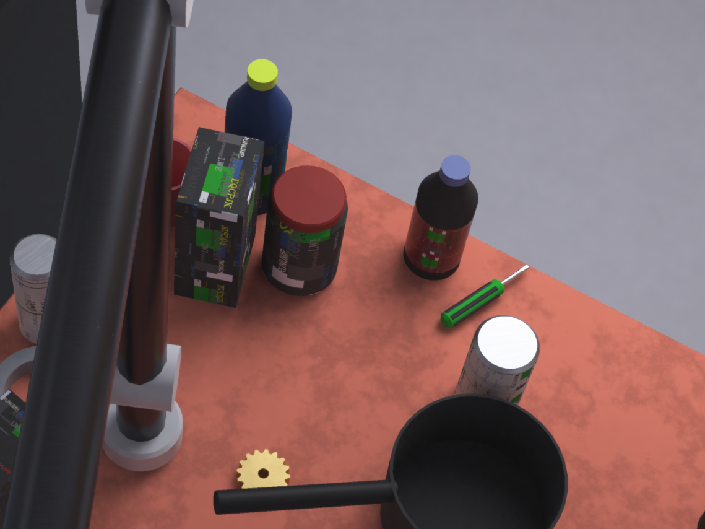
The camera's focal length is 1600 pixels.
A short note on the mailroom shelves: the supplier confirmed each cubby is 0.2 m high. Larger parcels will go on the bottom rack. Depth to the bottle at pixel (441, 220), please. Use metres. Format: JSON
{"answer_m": 1.63}
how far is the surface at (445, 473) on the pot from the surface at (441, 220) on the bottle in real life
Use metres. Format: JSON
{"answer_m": 0.26}
